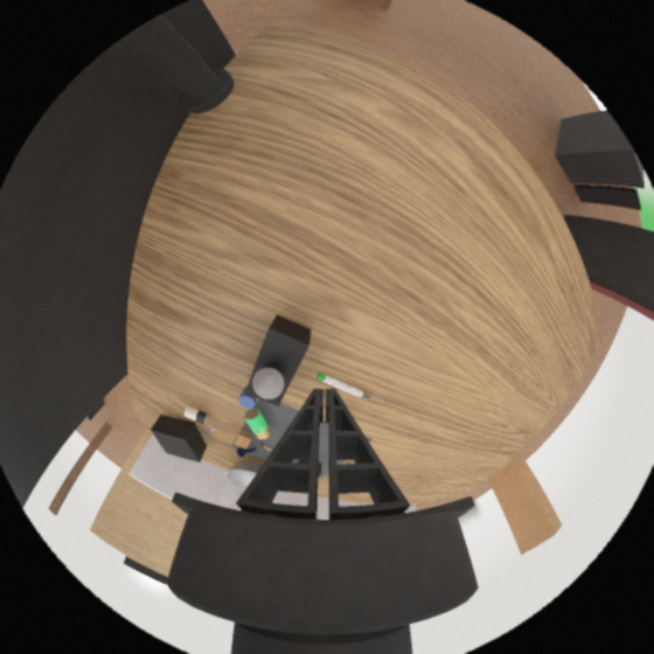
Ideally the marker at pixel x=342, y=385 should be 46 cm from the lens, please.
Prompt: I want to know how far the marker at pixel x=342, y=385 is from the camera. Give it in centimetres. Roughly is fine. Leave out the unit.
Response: 37

